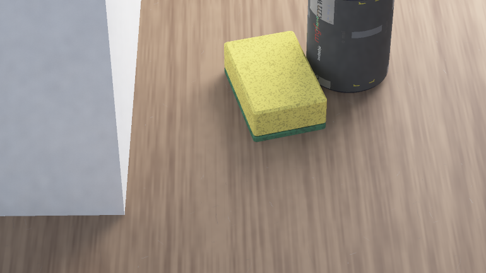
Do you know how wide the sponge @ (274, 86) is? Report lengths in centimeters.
~6.9 cm
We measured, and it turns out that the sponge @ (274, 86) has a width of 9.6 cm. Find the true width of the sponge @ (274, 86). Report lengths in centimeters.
9.6 cm
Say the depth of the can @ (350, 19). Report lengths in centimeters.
~158.1 cm
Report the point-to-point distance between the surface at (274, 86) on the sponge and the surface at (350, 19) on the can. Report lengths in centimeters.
~11.8 cm
